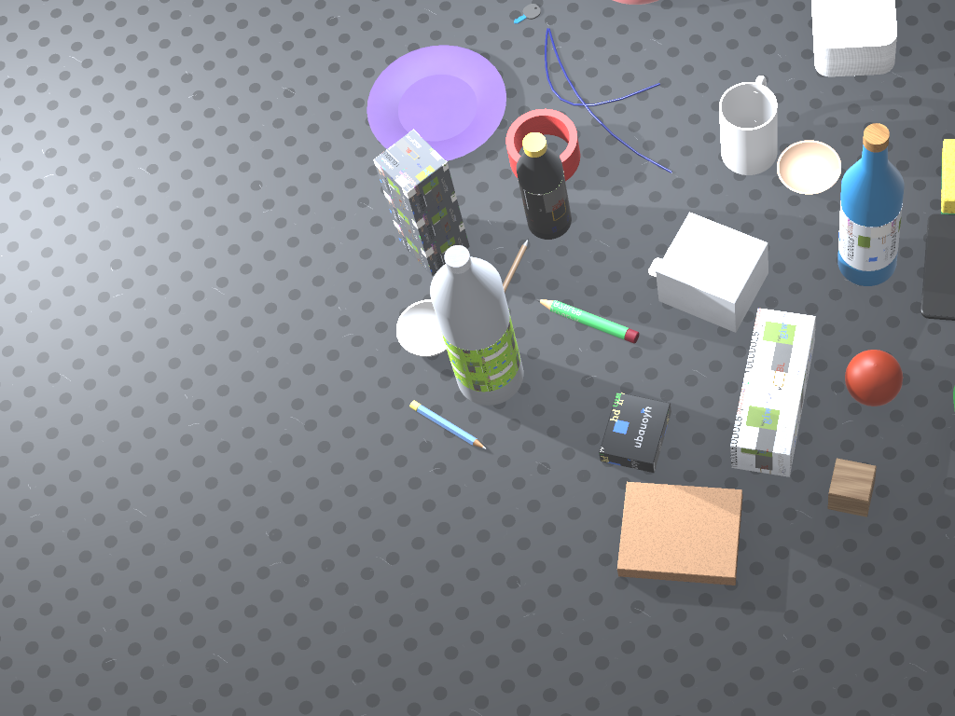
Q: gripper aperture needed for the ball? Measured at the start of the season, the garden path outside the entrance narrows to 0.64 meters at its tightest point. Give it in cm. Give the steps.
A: Distance from the camera ≈ 254.9 cm
Opposite edges: (845, 378), (902, 378)
Apparent size = 902 - 845 = 57 px
Focal length ≈ 2060 px
True size = distance from the camera · apparent size / focal length = 254.9 · 57 / 2060 = 7.1 cm
